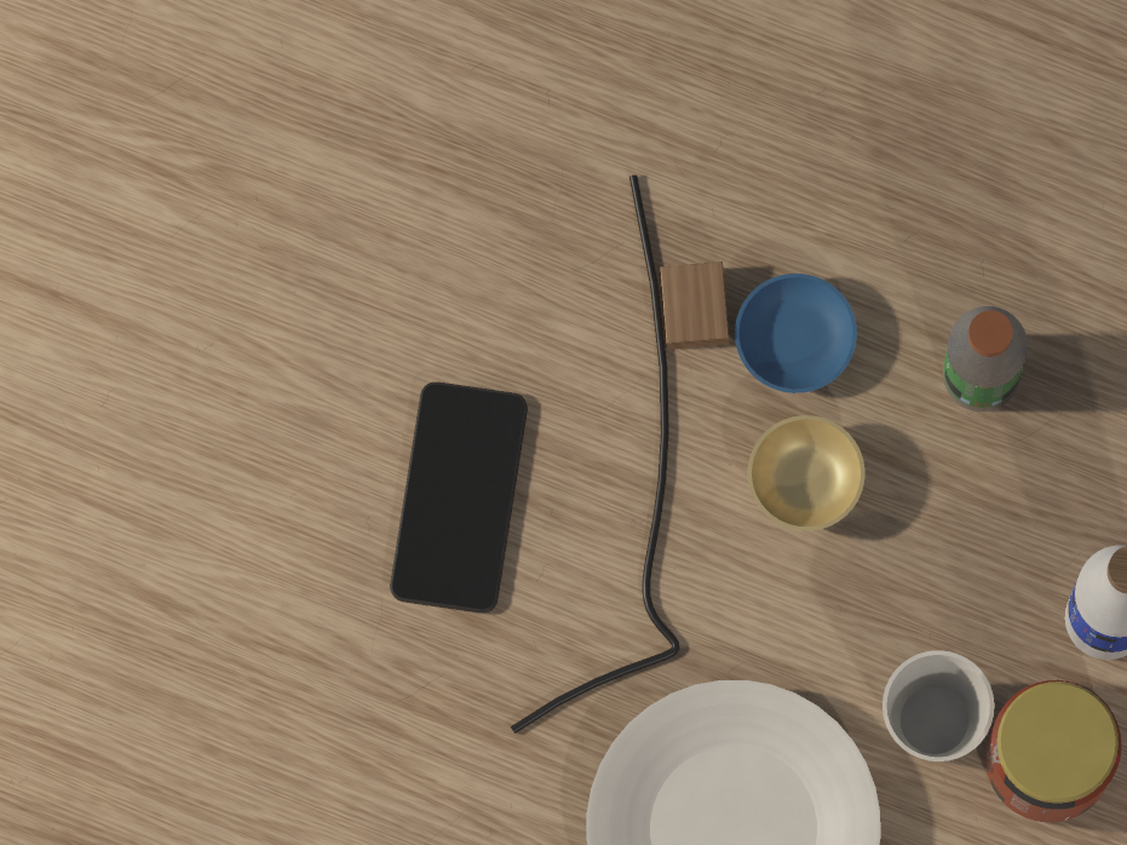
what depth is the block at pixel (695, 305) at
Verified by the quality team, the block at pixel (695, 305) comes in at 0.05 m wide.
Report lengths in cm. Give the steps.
Actual size ~ 5.0 cm (as stated)
Edges: (663, 308), (725, 302)
Size in the image = sqrt((725 - 663)**2 + (308 - 302)**2) = 62 px
Focal length ~ 4930 px
Distance = focal length * actual size / size in the image = 4930 * 5.0 / 62 = 397.6 cm
